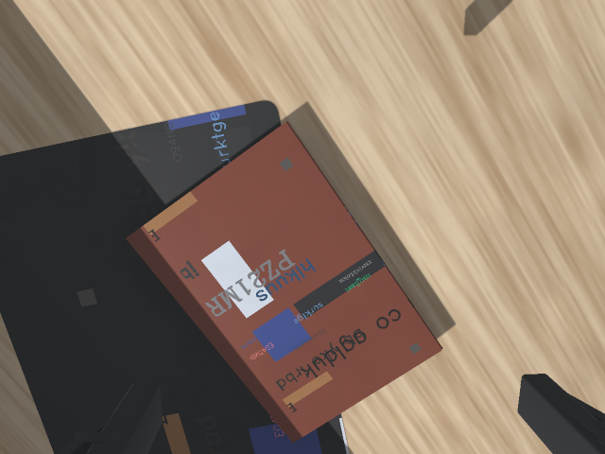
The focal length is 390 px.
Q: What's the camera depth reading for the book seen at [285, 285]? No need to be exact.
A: 25 cm
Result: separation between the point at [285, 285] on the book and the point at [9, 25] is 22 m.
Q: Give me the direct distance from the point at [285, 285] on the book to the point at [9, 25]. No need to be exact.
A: 22 m can't be right. It looks like about 22 cm.
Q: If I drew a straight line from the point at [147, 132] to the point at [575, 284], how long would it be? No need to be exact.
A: 30 cm
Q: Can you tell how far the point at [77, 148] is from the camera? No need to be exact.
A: 25 cm
